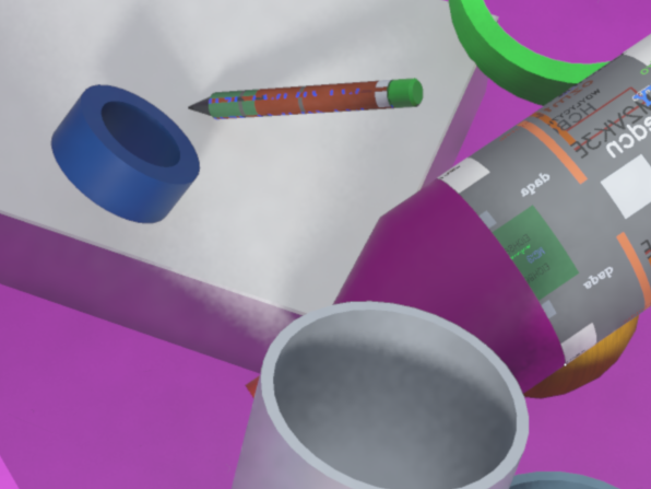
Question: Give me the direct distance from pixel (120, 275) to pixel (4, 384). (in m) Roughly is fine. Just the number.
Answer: 0.06

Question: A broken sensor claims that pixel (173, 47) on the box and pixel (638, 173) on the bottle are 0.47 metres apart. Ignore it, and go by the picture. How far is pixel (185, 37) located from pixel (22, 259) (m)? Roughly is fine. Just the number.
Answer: 0.11

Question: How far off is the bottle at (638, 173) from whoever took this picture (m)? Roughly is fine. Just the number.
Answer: 0.56

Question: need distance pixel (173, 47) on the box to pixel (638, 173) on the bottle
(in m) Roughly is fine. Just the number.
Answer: 0.22

